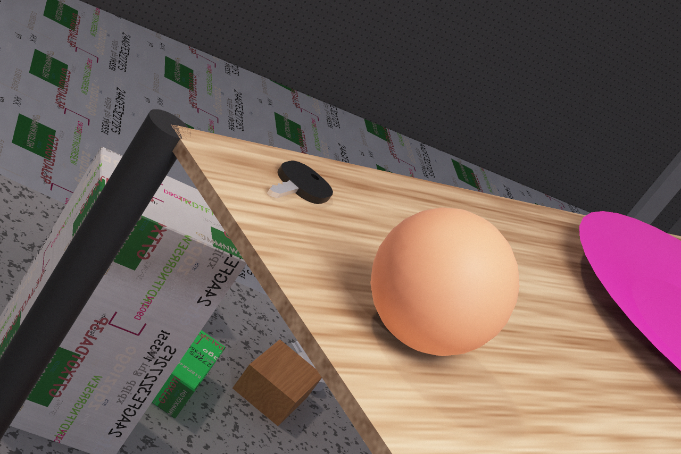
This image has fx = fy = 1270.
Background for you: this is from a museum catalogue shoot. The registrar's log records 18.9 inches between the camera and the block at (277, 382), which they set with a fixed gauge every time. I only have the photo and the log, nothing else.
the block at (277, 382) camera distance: 18.9 inches
